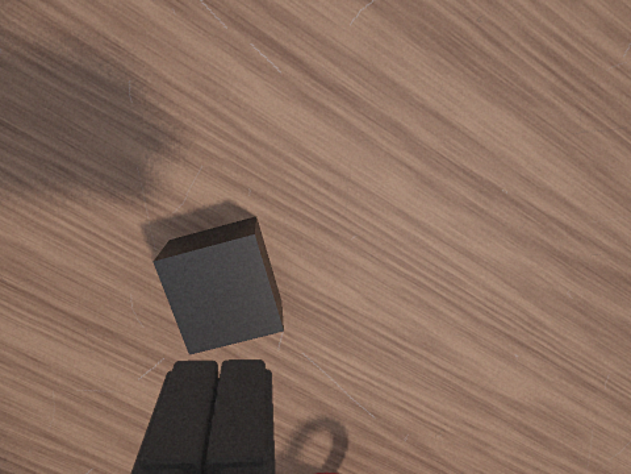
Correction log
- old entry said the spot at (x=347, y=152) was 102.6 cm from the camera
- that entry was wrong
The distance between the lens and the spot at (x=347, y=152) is 20.7 cm.
